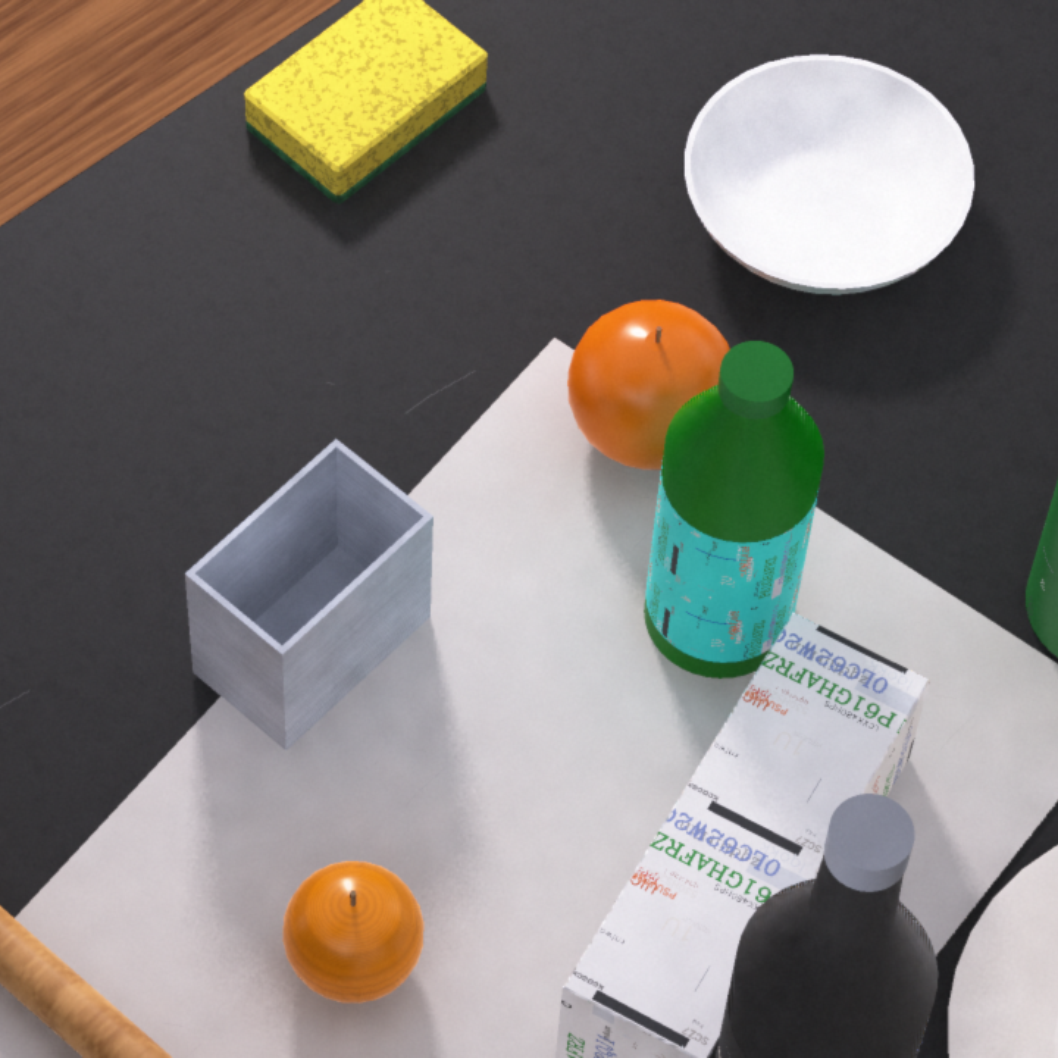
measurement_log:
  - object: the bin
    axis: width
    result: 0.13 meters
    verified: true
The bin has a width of 0.13 meters.
